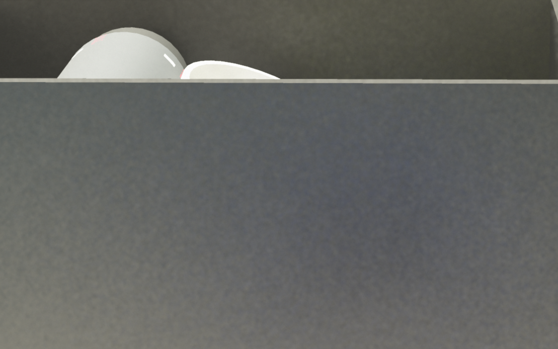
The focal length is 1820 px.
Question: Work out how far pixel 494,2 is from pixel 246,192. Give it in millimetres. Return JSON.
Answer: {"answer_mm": 224}

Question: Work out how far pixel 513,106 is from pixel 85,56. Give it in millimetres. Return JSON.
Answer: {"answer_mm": 226}

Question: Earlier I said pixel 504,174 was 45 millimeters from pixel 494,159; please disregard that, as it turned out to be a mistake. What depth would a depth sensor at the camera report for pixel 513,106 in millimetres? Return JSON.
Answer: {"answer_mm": 723}

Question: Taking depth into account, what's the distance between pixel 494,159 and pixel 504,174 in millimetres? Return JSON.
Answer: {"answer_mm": 7}

